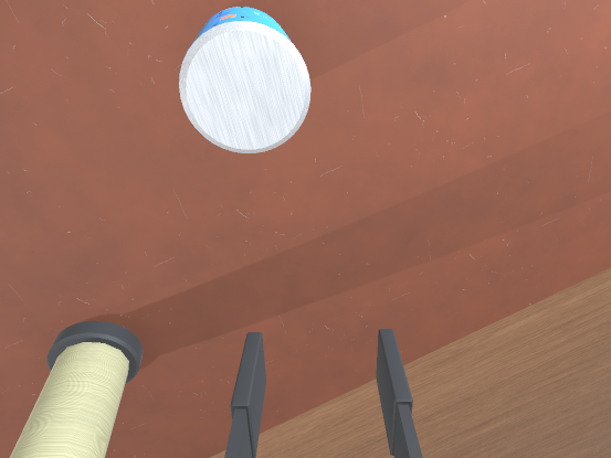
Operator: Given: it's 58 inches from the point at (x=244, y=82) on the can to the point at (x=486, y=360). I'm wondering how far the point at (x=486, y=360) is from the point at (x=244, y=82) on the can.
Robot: 58 inches
